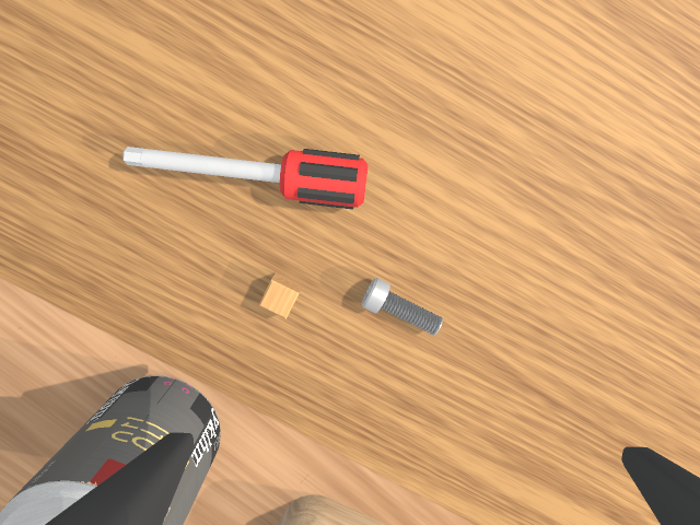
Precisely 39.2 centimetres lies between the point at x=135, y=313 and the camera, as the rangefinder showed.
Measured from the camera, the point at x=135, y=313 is 39.2 centimetres away.
